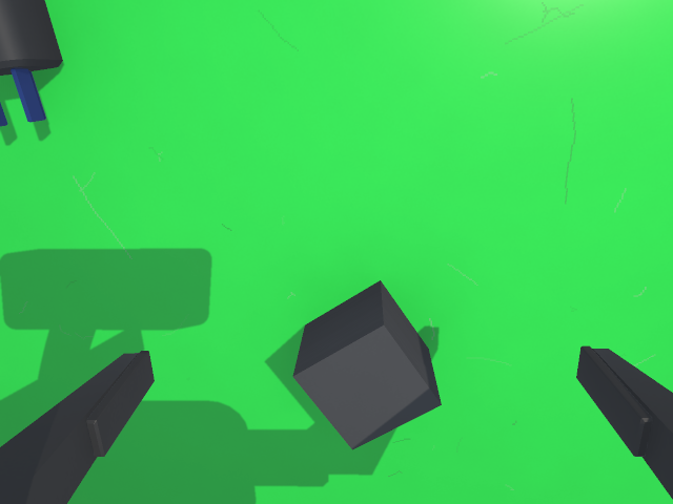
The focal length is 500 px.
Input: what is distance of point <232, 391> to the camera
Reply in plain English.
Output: Roughly 21.1 centimetres.
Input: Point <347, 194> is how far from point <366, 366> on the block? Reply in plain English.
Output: That's roughly 6.1 centimetres.
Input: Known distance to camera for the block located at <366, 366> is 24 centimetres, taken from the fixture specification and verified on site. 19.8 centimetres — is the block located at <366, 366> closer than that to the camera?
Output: no
